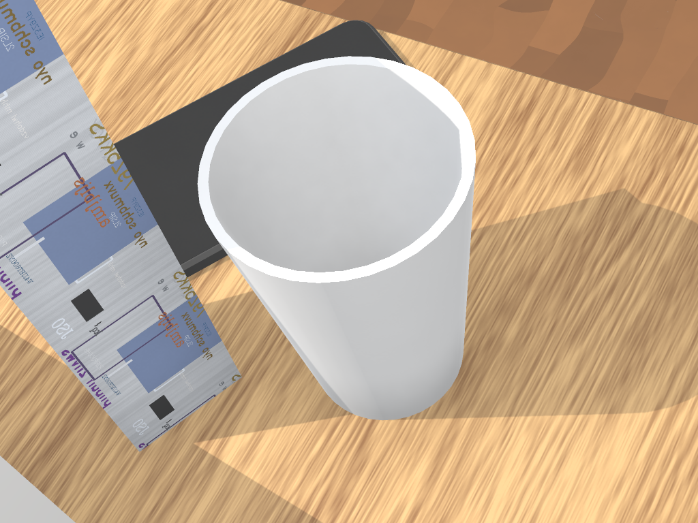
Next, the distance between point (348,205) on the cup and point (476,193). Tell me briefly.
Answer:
approx 7.4 cm
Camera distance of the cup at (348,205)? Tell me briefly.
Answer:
35.5 cm.
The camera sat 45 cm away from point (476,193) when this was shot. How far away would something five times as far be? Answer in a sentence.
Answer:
It works out to 225 cm.
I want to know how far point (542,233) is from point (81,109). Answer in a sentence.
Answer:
I get 21.2 cm.
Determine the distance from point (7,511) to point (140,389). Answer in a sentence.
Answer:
I get 8.5 cm.
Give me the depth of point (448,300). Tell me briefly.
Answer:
34 cm from the camera.
